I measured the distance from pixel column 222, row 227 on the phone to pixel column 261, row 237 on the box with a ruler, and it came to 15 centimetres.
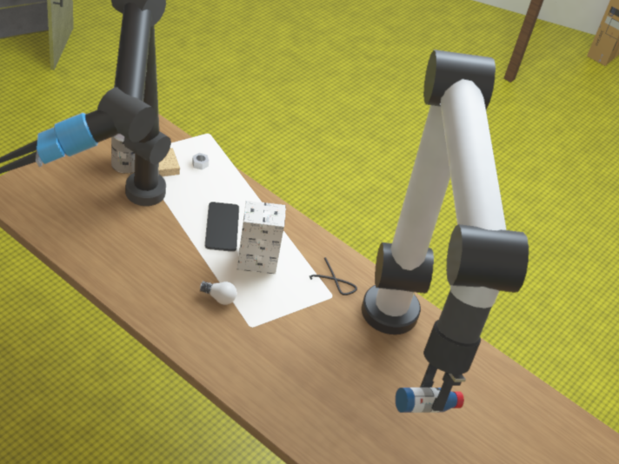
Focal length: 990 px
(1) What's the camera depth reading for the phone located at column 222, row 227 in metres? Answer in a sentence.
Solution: The depth is 1.89 metres.
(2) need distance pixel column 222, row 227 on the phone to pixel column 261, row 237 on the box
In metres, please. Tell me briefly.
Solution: Based on your figure, 0.15 metres.
